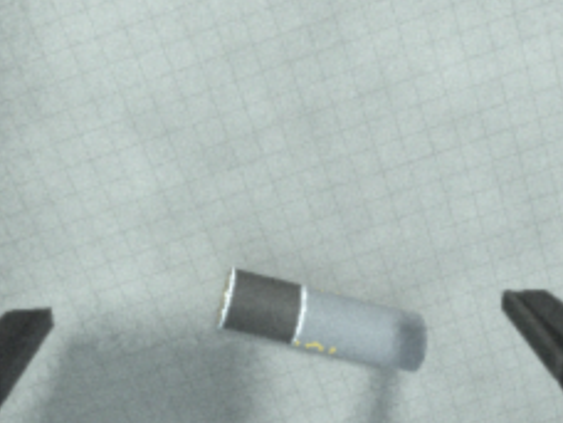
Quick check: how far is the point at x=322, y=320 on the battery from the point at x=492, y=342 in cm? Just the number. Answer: 6.8
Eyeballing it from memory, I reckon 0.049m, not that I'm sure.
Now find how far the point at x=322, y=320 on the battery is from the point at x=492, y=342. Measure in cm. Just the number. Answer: 6.8
